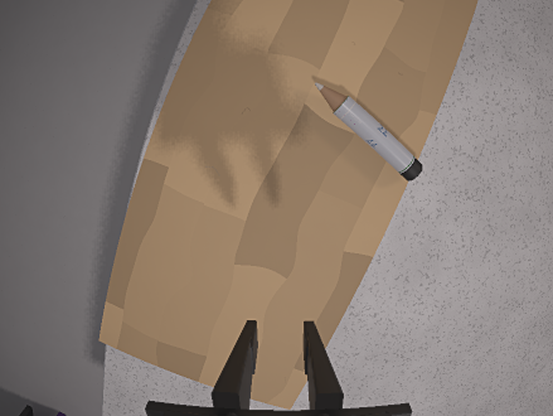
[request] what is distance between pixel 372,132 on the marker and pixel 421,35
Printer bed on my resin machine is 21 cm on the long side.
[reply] 9.9 cm.
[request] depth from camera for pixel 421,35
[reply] 23.6 cm.
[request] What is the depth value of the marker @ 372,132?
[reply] 23.4 cm.
